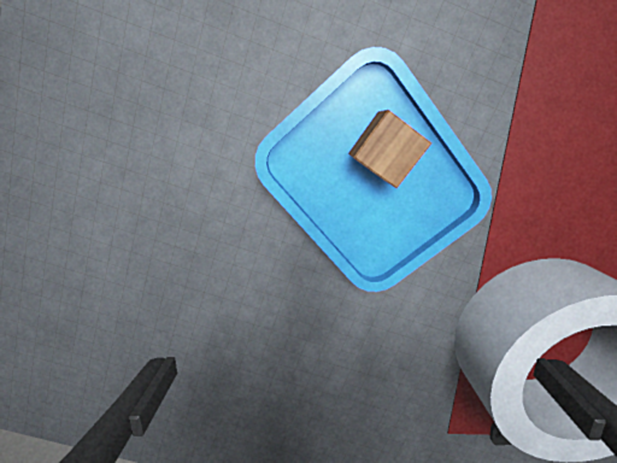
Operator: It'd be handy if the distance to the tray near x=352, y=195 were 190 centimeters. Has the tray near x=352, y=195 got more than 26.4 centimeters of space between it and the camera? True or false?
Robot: False.
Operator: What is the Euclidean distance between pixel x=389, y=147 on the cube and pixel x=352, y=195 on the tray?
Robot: Approximately 4.2 centimeters.
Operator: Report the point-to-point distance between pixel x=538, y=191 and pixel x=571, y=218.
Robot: Approximately 2.9 centimeters.
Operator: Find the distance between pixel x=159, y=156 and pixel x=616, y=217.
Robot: Approximately 27.5 centimeters.
